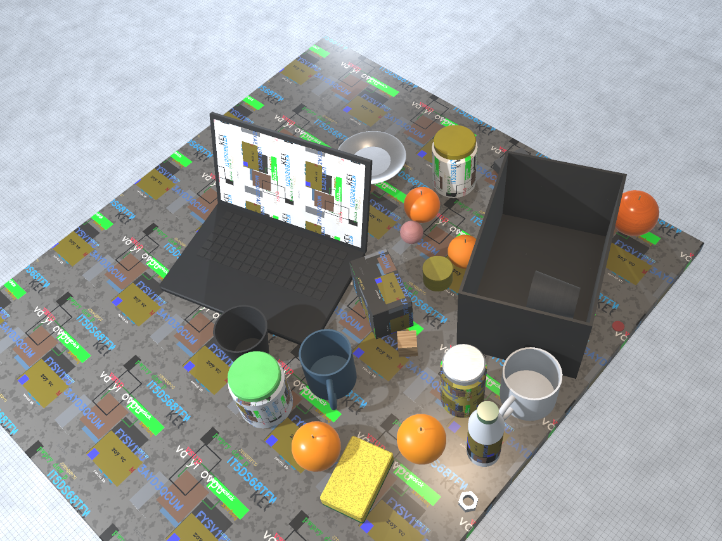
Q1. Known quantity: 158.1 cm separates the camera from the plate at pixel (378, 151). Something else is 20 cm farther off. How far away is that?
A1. 178.1 cm

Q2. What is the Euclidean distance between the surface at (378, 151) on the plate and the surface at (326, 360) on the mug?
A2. approx. 47.9 cm

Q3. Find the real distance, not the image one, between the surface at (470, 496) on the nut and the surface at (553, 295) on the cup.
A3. approx. 35.1 cm

